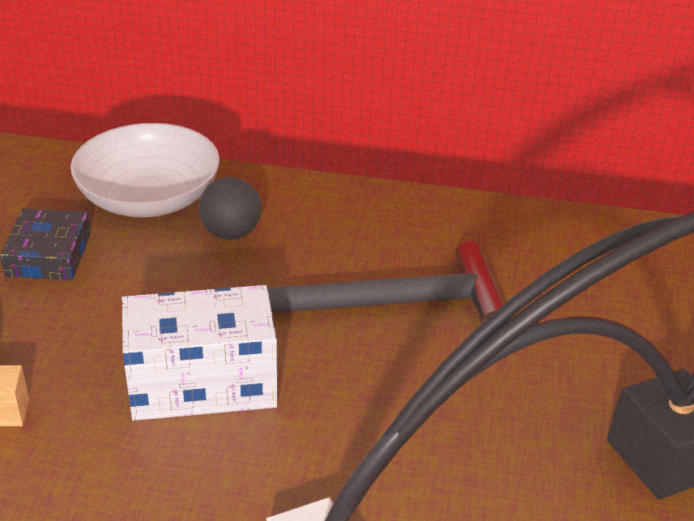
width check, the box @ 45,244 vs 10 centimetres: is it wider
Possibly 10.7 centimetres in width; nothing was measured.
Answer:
No.
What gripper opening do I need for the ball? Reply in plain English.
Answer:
Something like 6.4 centimetres.
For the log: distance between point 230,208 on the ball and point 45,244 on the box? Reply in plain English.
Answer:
My estimate is 19.3 centimetres.
